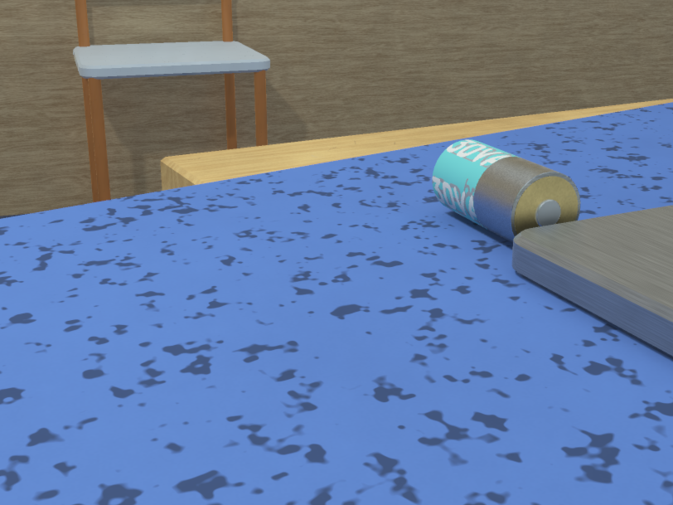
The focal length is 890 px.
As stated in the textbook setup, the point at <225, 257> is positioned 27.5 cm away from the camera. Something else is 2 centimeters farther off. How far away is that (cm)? 29.5
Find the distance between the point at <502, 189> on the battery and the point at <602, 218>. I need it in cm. 3.2
